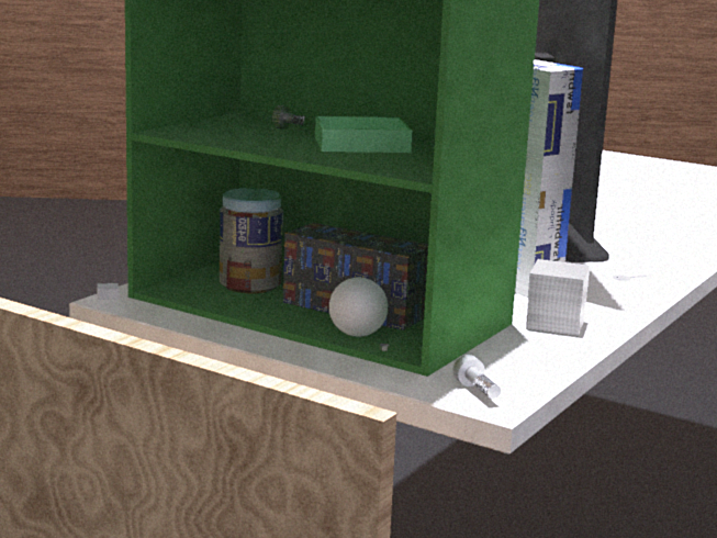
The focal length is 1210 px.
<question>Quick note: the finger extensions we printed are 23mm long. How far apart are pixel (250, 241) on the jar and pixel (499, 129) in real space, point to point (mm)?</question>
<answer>About 346 millimeters apart.</answer>
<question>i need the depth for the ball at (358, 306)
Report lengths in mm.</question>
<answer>Looks like 1335 millimeters.</answer>
